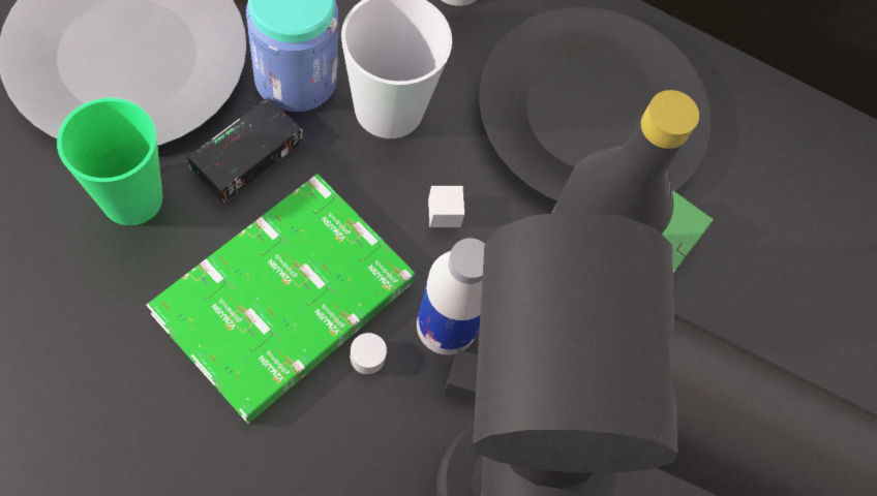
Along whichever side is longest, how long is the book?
0.18 m.
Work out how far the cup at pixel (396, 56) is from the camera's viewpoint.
0.879 m.
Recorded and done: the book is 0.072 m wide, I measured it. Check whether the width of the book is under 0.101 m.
Yes.
